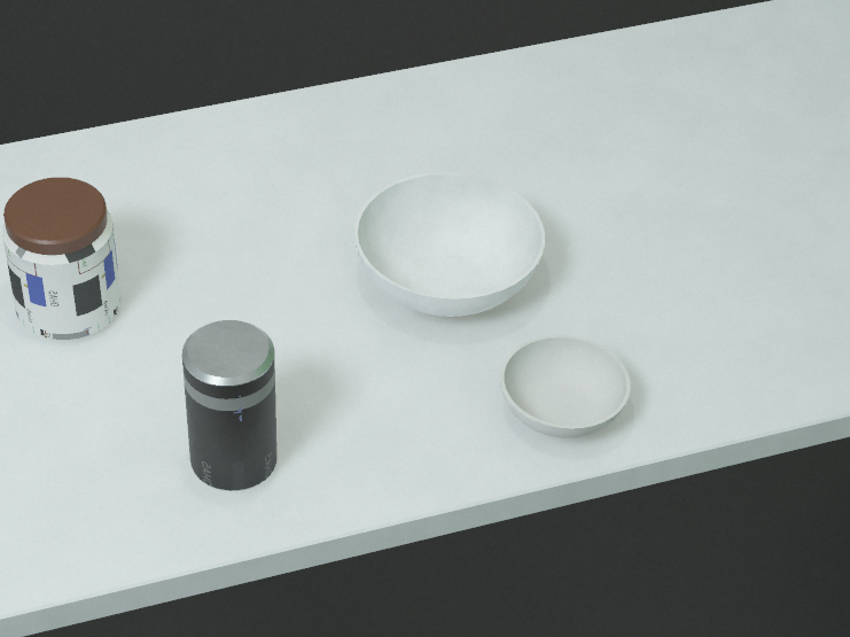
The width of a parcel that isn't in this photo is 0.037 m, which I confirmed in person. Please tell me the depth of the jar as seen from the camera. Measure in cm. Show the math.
Actual size ≈ 8.4 cm
Edges: (9, 267), (115, 249)
Size in the image = √((115 − 9)² + (267 − 249)²) = 108 px
Focal length ≈ 1750 px
Depth = focal length × actual size ÷ size in the image = 1750 × 8.4 ÷ 108 = 136.1 cm
